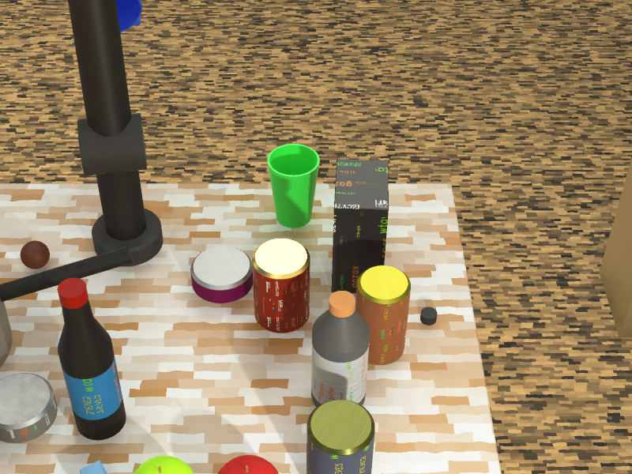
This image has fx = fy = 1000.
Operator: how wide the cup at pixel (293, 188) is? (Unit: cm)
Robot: About 6.5 centimeters
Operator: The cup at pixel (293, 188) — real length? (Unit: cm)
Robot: About 12.2 centimeters
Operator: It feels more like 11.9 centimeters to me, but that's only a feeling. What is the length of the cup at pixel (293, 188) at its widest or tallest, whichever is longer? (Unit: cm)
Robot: About 12.2 centimeters
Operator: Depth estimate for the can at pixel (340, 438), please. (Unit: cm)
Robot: About 107.1 centimeters
